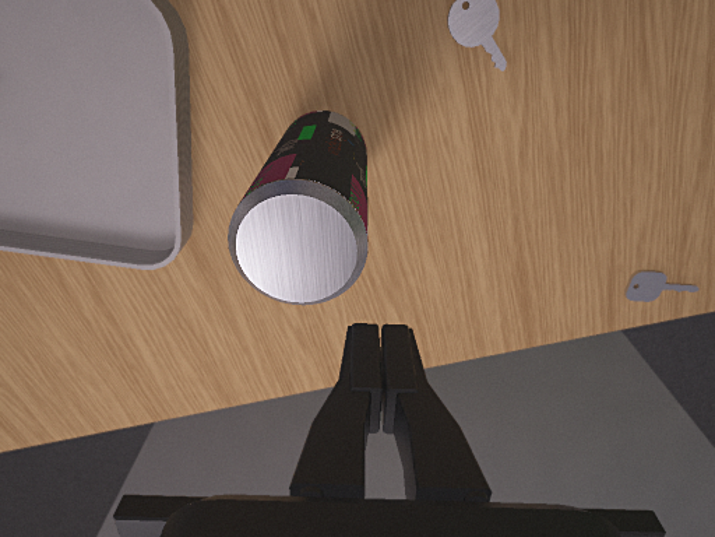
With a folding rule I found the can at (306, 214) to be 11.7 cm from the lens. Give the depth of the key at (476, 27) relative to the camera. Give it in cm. 17.9 cm
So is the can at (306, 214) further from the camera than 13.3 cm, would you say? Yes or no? no
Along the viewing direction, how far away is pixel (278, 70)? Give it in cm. 18.9 cm
